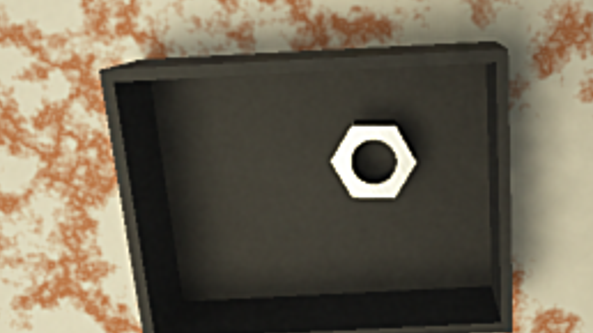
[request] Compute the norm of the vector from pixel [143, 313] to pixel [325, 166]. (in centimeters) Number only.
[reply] 8.1
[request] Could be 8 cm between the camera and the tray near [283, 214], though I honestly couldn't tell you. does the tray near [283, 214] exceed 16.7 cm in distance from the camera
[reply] yes
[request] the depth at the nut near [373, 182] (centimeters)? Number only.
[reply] 26.3
